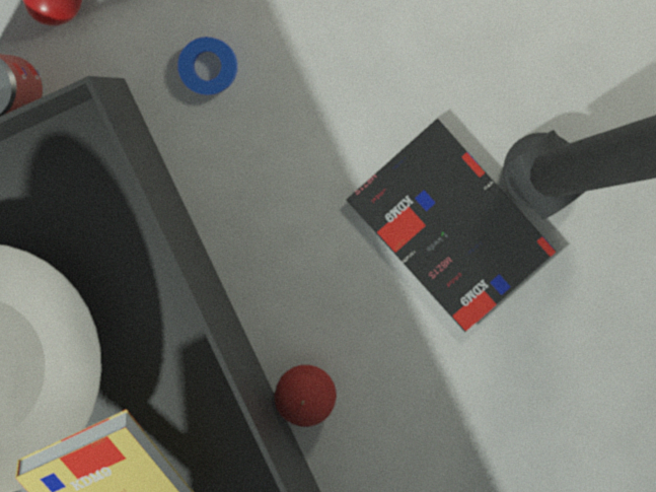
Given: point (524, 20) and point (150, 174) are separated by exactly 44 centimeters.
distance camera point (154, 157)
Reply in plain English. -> That's 159 centimeters.
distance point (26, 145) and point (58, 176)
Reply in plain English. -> I get 5 centimeters.
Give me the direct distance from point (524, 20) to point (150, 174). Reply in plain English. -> 44 centimeters
